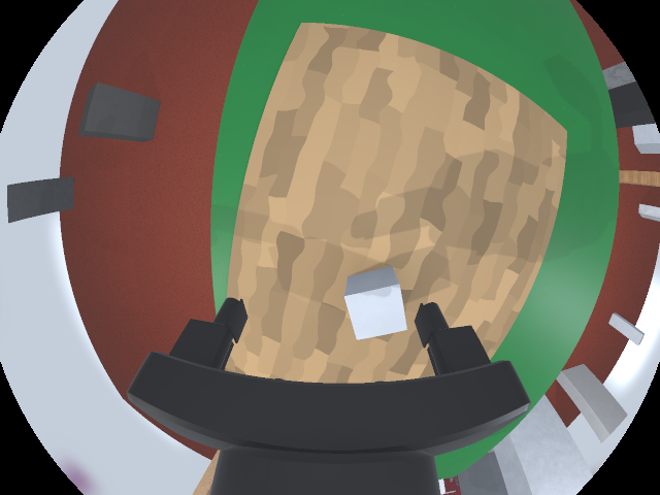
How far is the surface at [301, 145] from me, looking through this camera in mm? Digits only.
160

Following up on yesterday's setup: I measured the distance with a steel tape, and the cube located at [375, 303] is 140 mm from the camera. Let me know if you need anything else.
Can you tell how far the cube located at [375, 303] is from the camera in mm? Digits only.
140

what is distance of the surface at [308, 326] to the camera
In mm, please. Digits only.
195

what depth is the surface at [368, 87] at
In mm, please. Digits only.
140

